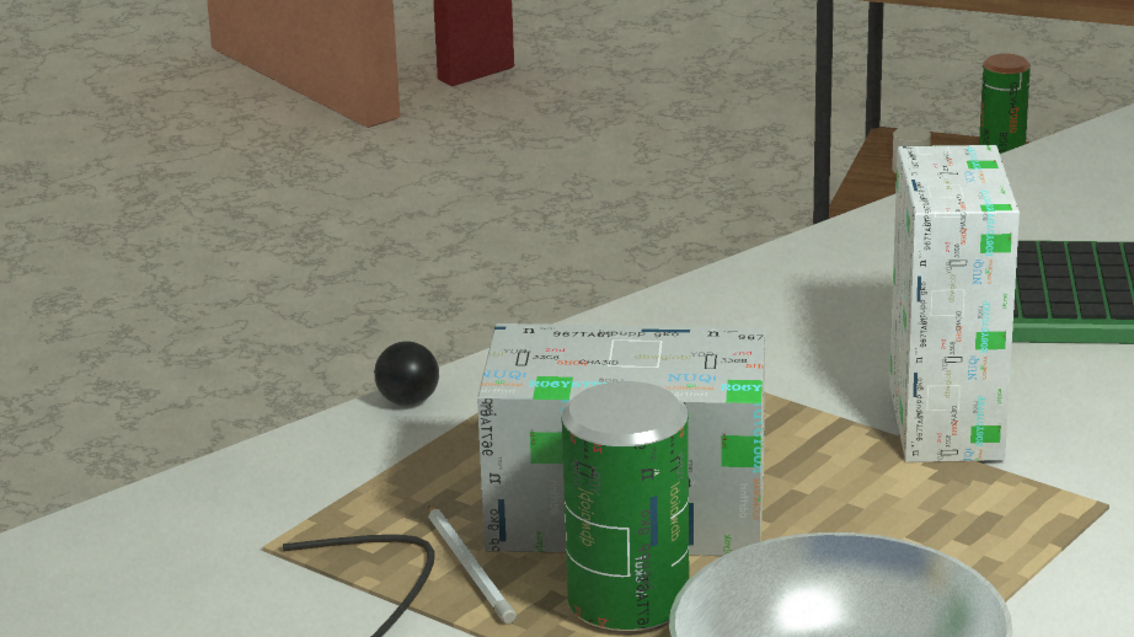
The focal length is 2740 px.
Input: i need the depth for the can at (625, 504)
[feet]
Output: 4.7
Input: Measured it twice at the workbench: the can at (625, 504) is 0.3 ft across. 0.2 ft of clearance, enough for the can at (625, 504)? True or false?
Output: false
